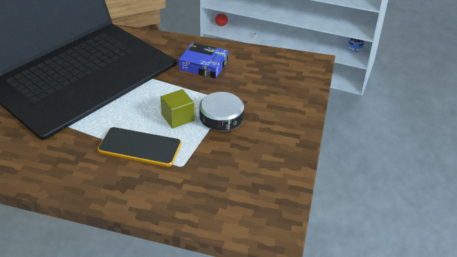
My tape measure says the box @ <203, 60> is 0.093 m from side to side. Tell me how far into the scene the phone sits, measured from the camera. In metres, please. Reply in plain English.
1.011 m from the camera.
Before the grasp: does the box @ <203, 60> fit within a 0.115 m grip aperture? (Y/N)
Y
